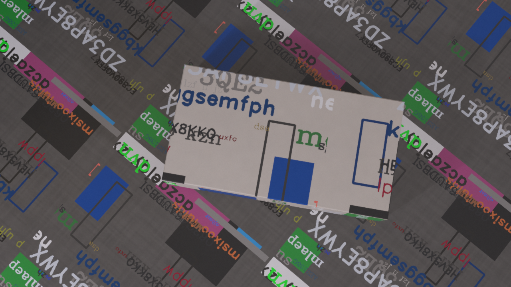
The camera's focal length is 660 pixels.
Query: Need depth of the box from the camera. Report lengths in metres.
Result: 0.499 m, roughly.
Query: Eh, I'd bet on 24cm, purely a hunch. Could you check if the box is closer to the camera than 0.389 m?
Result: No
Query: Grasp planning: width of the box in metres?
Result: Just about 0.093 m.
